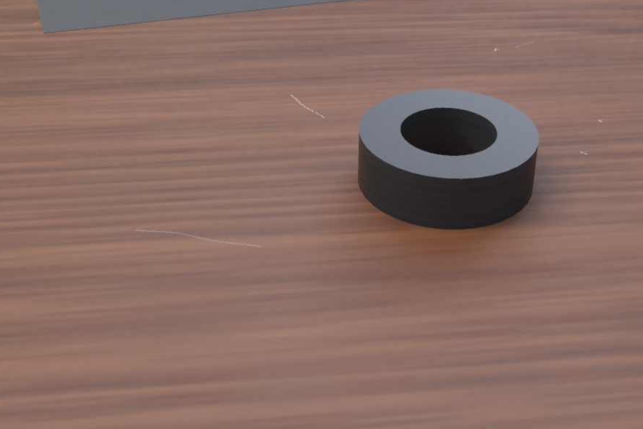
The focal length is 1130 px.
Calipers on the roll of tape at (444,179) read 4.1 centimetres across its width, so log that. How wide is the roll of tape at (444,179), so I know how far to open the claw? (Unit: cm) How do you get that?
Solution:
Actual span ≈ 4.1 cm, as given
There's nothing to calculate: the width is 4.1 cm.
